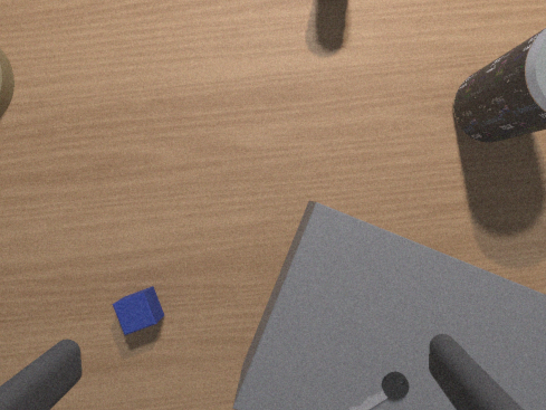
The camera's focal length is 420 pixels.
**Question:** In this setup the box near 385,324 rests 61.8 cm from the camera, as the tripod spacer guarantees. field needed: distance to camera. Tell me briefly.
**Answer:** The answer is 61.8 cm.

